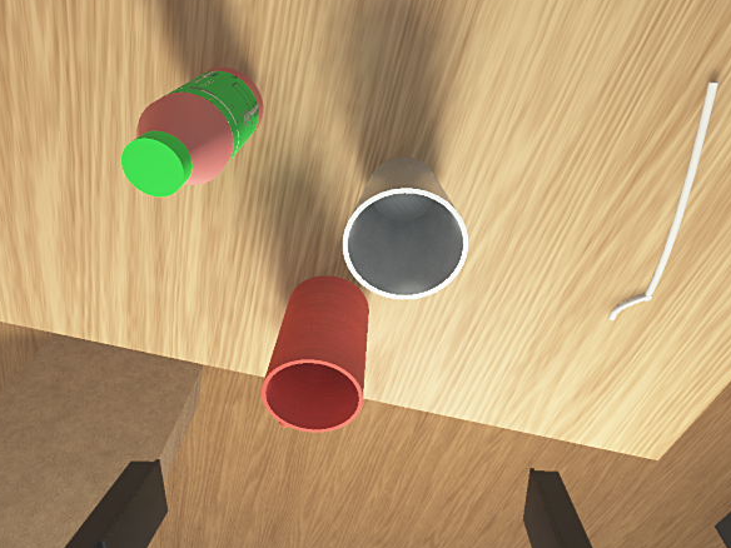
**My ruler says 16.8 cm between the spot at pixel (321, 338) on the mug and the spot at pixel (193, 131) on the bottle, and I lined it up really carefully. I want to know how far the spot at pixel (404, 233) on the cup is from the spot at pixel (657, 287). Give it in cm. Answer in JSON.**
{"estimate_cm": 24}

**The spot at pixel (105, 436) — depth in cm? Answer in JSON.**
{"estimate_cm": 145.4}

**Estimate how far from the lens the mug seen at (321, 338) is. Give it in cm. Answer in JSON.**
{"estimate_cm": 36.8}

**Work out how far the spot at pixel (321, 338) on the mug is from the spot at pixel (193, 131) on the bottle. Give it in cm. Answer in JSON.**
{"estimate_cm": 16.8}

